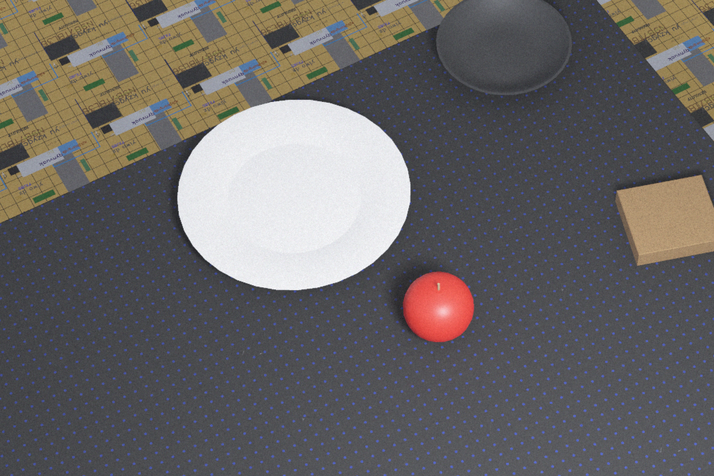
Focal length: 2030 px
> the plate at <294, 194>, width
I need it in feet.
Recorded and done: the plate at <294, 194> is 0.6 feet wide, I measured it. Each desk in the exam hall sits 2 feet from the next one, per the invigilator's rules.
0.6 feet.
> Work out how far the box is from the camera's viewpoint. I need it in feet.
5.1 feet.
